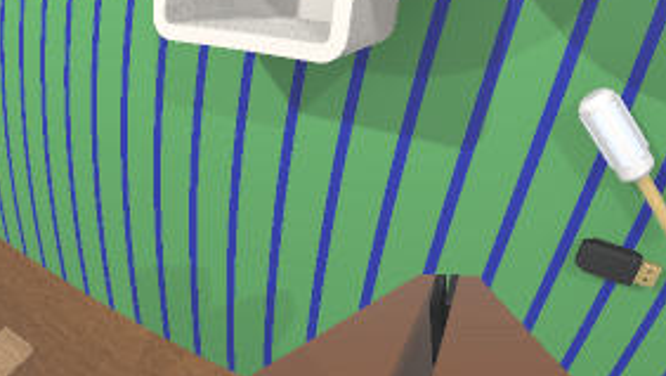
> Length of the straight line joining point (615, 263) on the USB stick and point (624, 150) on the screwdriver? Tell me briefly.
~62mm
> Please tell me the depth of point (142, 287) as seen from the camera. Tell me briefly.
383mm, roughly.
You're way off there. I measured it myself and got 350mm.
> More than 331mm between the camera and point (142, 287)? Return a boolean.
True
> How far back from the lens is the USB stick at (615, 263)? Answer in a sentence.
The depth is 200mm.
